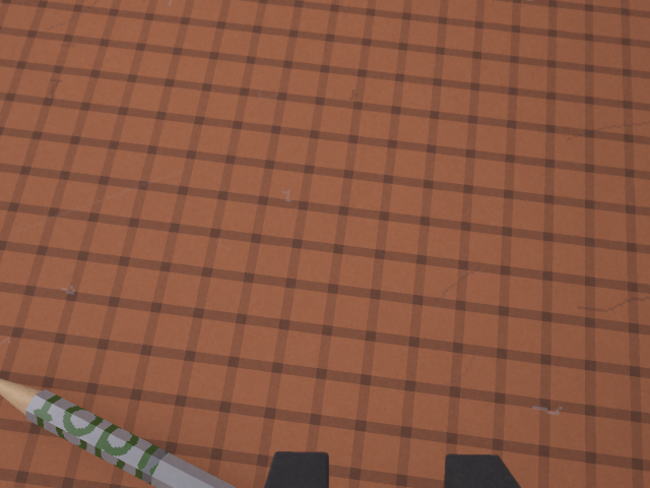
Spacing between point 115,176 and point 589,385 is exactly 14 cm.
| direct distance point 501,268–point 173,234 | 9 cm |
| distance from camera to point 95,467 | 16 cm |
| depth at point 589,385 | 17 cm |
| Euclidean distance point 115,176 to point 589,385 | 14 cm |
